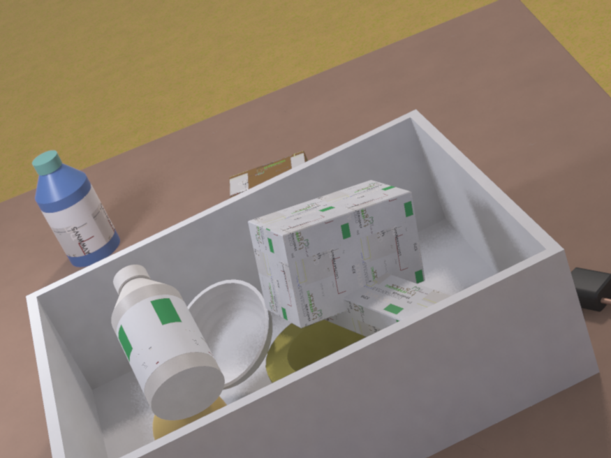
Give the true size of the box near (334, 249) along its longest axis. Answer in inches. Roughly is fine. About 5 in, I think.
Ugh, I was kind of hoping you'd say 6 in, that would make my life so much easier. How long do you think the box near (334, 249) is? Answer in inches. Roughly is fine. I make the box near (334, 249) about 5 in.
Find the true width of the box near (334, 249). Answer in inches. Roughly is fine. Close to 3 in.
